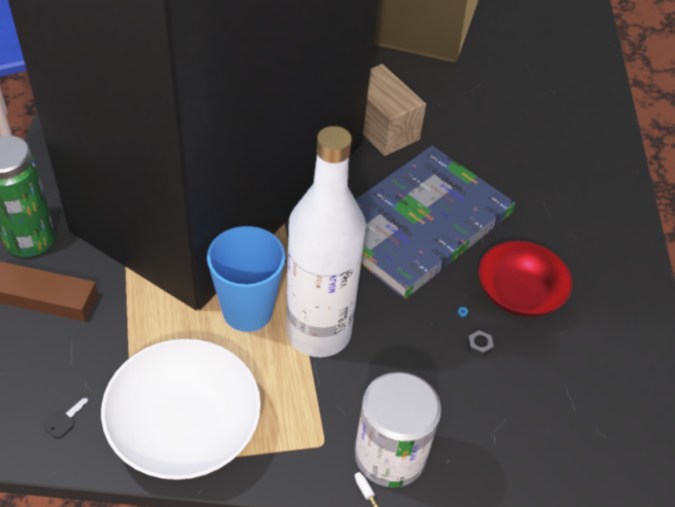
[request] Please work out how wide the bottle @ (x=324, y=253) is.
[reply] Approximately 2.9 in.
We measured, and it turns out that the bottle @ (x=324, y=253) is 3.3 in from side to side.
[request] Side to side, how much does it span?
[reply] 3.3 in wide.
